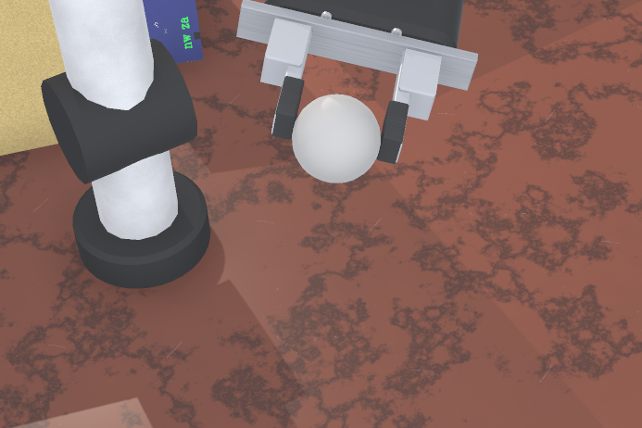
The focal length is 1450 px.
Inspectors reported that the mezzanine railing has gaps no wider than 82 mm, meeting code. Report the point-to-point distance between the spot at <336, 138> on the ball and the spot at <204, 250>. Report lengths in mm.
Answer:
Roughly 486 mm.
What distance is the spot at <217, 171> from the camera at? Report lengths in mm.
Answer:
About 1168 mm from the camera.
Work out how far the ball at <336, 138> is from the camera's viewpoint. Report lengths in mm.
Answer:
628 mm.
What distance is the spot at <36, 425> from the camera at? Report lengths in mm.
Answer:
I'd say 1008 mm.
